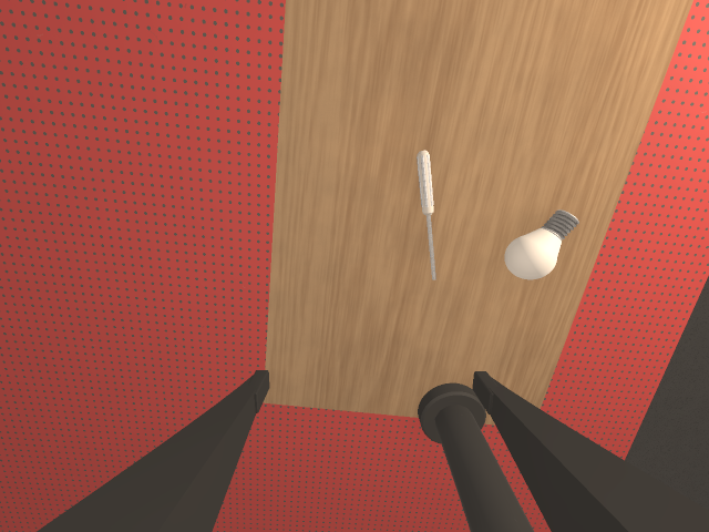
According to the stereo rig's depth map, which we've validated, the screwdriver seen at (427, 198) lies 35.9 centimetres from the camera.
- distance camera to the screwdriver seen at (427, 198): 35.9 centimetres.
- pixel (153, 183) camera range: 36.3 centimetres.
